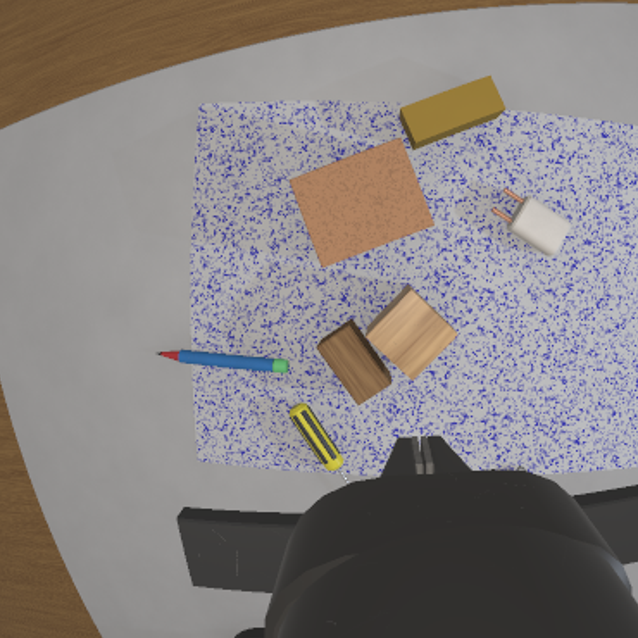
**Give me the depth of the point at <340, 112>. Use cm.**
39

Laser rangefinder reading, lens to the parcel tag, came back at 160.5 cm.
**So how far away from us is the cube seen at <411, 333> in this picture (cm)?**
36.1

